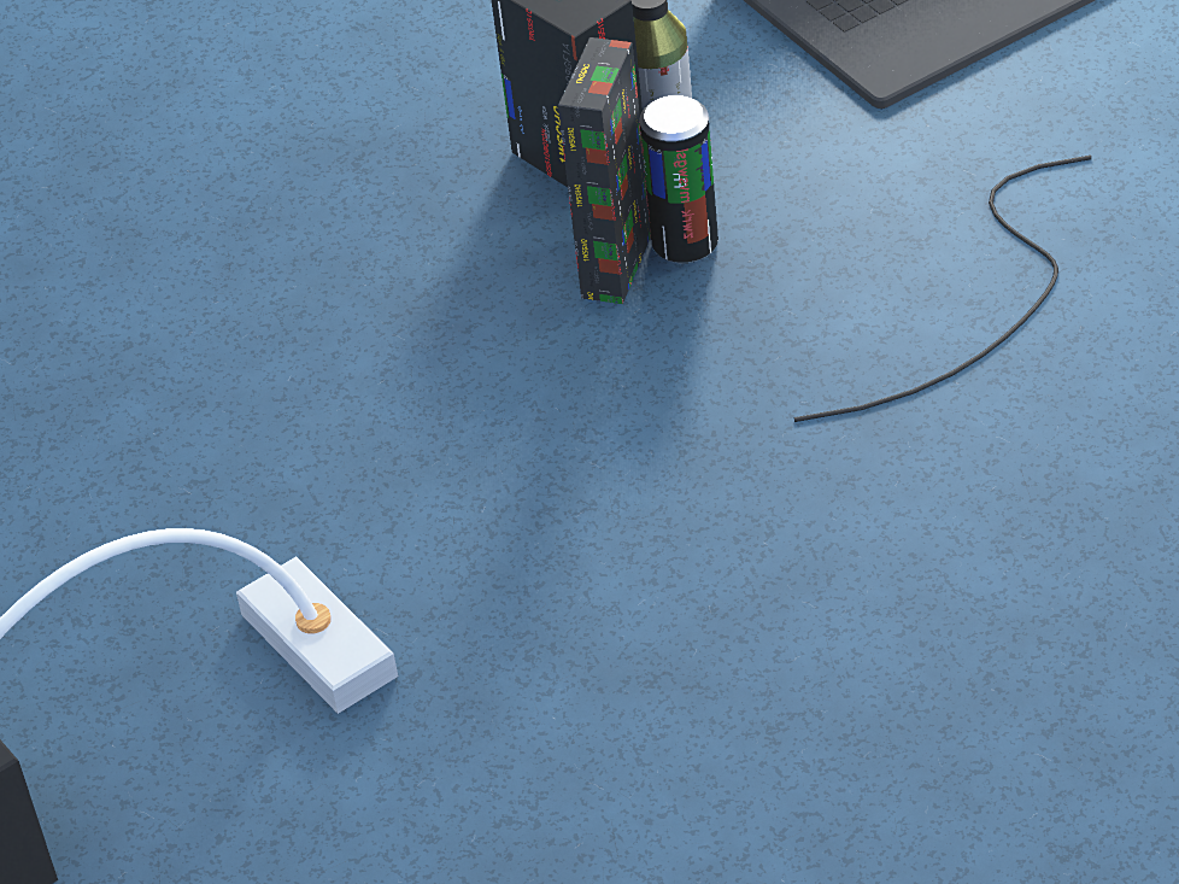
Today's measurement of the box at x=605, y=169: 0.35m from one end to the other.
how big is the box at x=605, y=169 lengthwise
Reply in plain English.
You said it's 0.35m.
